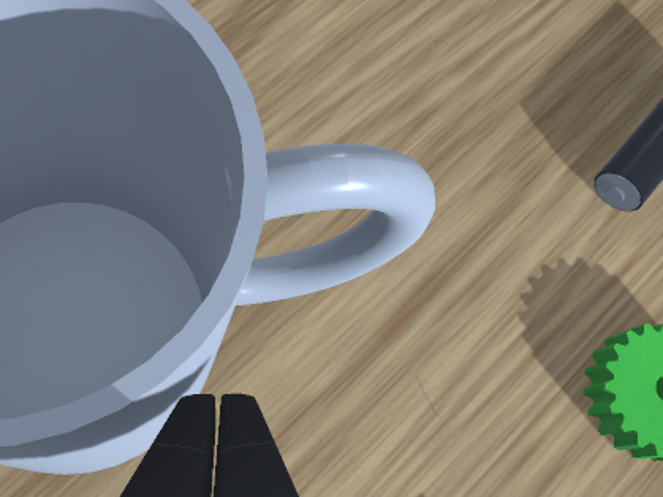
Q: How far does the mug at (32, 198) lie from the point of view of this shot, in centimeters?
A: 18.3 centimeters
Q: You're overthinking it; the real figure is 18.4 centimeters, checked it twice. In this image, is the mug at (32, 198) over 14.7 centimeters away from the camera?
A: Yes
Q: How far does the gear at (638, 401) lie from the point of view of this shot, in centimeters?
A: 20 centimeters
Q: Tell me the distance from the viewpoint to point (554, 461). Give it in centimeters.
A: 20.2 centimeters
